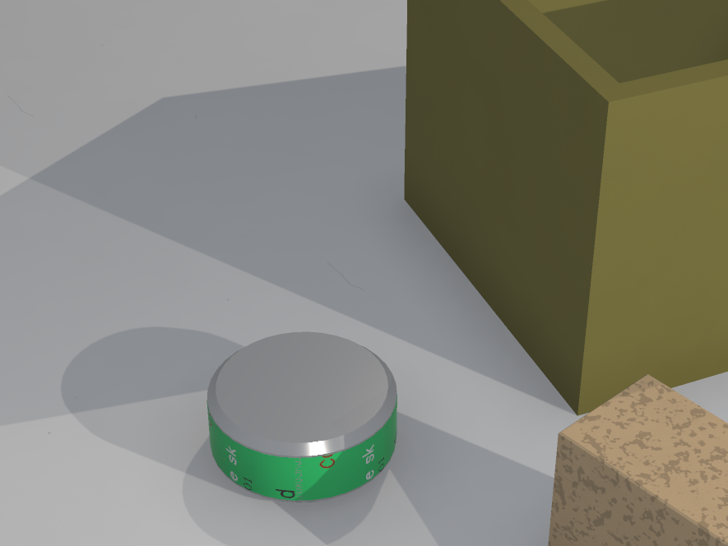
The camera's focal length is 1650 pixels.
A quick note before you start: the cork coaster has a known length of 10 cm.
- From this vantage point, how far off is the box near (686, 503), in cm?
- Around 61.5 cm
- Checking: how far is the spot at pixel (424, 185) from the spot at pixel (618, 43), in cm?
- Around 13.5 cm
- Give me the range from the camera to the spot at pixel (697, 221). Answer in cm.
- Around 73.4 cm
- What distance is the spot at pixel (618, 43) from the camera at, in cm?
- Around 90.6 cm
